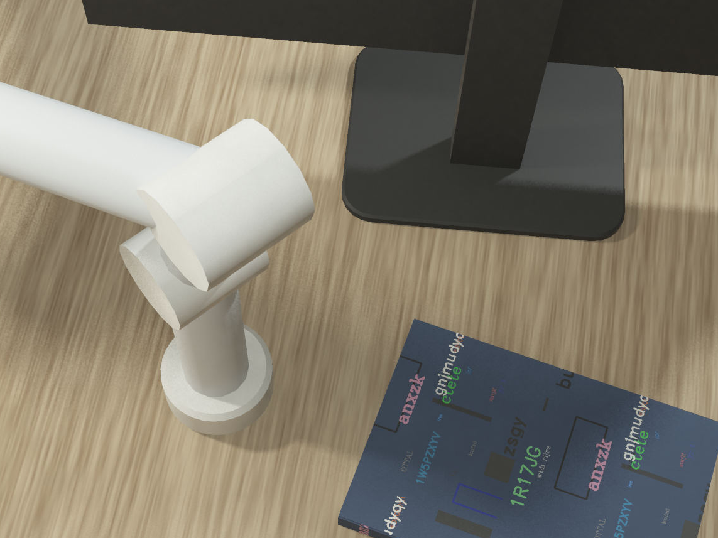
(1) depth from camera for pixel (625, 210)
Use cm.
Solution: 99.8
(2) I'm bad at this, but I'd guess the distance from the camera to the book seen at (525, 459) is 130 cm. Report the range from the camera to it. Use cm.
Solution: 88.3
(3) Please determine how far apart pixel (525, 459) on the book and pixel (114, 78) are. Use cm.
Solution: 45.6
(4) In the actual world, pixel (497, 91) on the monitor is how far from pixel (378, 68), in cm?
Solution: 15.9
